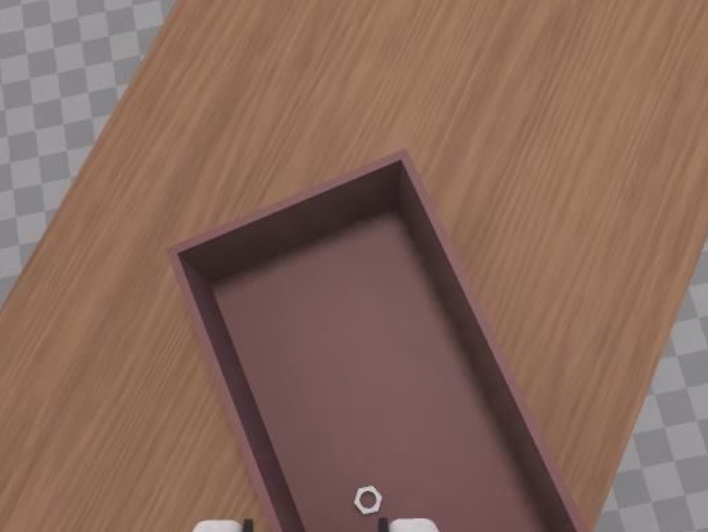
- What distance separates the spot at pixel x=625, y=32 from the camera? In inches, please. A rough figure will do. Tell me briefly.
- Roughly 14 inches from the viewpoint.
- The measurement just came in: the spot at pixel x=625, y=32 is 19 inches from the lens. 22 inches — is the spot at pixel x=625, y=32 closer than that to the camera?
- Yes.
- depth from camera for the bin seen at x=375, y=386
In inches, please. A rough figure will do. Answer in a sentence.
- The depth is 17 inches.
